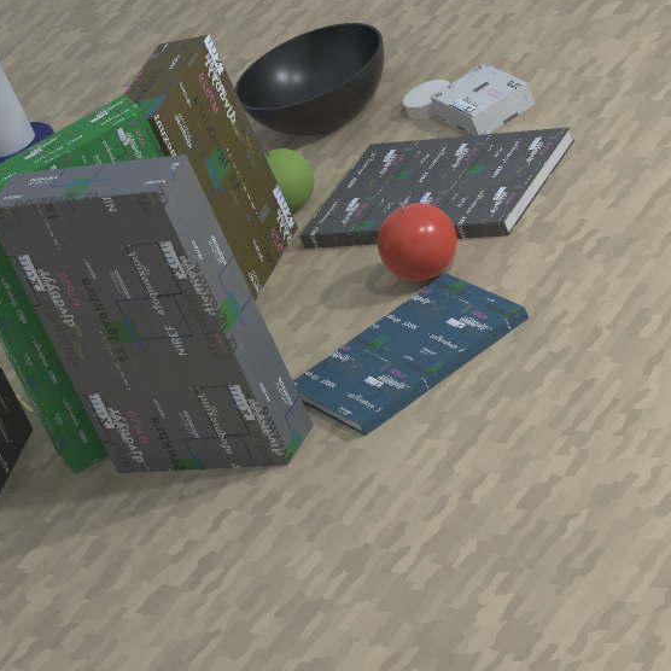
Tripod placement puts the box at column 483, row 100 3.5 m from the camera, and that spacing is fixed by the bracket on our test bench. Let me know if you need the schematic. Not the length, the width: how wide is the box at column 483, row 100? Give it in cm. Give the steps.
Distance ≈ 350.0 cm, as given
Endpoints: (448, 122), (518, 78)
Span in pixels = √((518 − 448)² + (122 − 78)²) = 83 px
Focal length ≈ 3210 px
Real span = distance × span in pixels ÷ focal length = 350.0 × 83 ÷ 3210 = 9.0 cm
